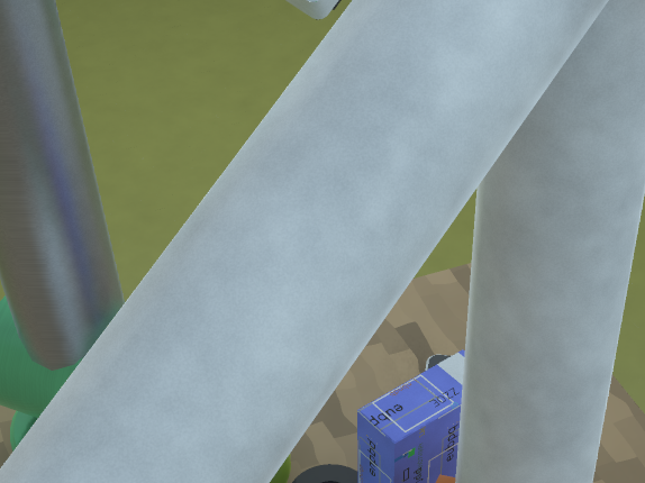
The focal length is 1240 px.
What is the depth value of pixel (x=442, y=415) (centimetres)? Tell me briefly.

The depth of pixel (x=442, y=415) is 80.3 cm.

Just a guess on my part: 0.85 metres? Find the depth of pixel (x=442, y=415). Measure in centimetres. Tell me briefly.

The range from the camera to pixel (x=442, y=415) is 80.3 cm.

